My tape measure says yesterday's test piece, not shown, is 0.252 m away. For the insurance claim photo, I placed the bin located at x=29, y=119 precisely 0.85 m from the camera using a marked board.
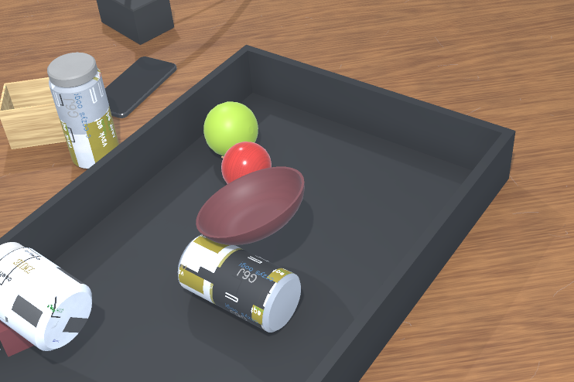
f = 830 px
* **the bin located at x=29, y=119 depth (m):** 0.85
